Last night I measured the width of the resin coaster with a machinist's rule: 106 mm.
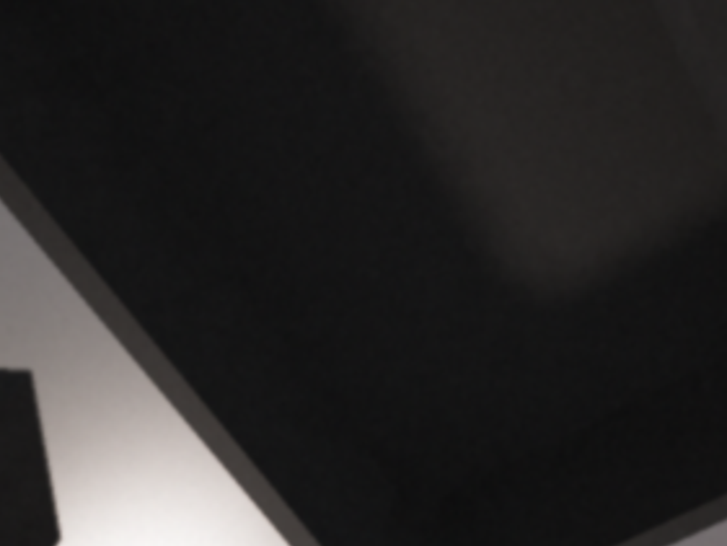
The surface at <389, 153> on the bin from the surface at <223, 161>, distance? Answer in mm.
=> 38 mm
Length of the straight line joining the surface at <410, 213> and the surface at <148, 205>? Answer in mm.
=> 59 mm
